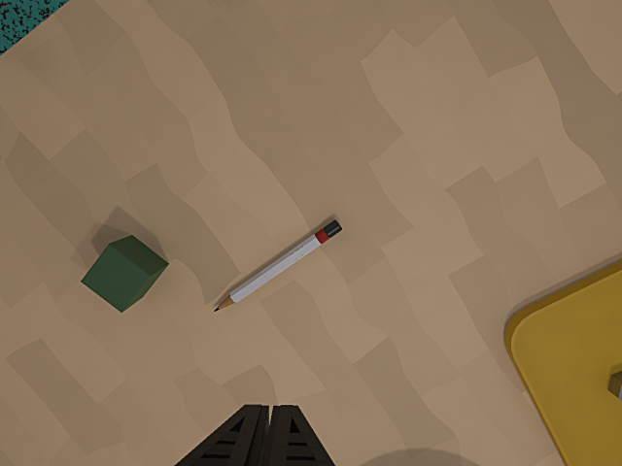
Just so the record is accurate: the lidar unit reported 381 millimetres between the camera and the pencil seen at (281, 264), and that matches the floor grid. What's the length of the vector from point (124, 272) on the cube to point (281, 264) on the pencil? 139 millimetres.
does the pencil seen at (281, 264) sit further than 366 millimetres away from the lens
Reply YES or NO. YES.
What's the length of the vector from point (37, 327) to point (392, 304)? 363 millimetres.
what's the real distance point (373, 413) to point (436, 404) 66 millimetres.
